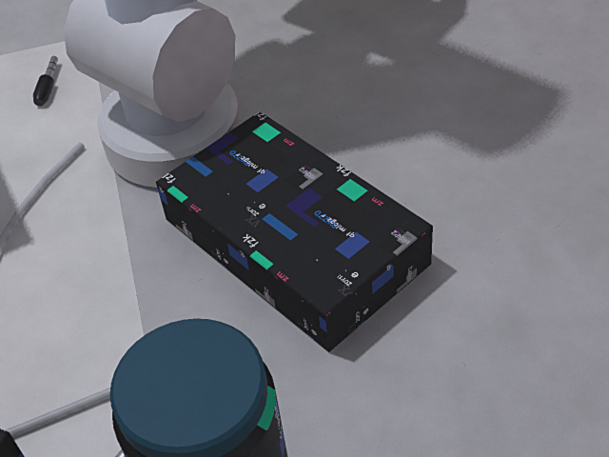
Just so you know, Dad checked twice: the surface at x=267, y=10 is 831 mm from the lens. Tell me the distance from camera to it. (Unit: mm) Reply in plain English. In camera coordinates, the surface at x=267, y=10 has a depth of 831 mm.
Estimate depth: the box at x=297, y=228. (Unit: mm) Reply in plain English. The depth of the box at x=297, y=228 is 601 mm.
